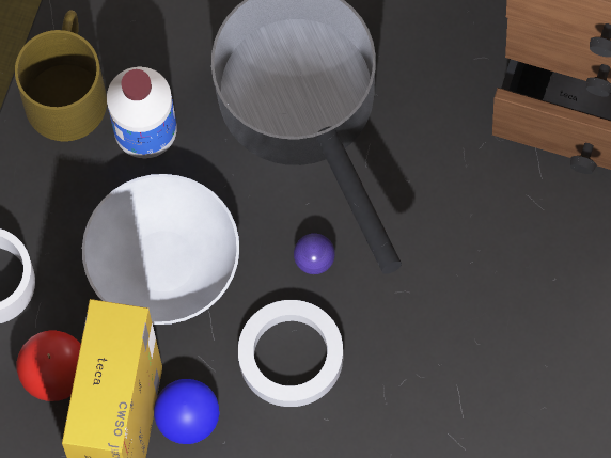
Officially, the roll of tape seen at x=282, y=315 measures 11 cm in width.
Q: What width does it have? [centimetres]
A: 11 cm.
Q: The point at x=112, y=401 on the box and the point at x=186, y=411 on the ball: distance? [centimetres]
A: 18 cm.
